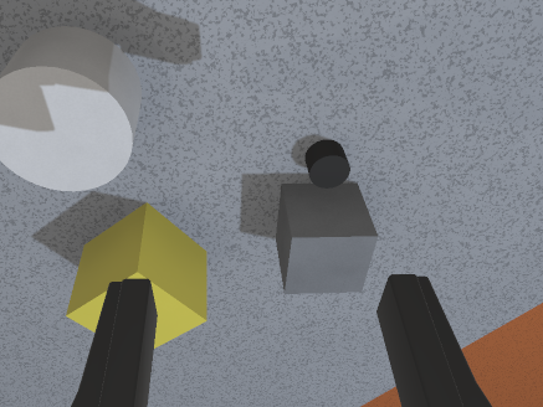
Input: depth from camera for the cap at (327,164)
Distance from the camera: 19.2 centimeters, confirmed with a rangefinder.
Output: 19.2 centimeters
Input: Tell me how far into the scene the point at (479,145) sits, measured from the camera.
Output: 20.9 centimeters
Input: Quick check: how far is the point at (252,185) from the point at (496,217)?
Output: 11.8 centimeters
